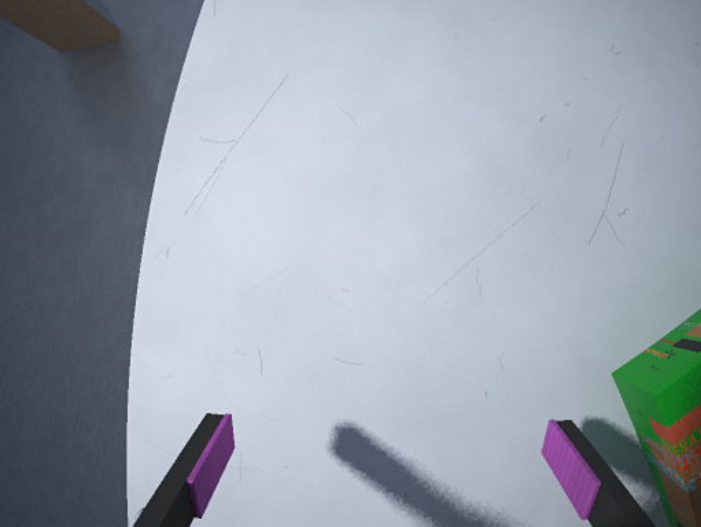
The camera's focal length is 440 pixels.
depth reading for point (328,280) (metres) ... 0.15
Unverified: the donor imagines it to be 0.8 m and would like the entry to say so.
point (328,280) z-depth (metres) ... 0.15
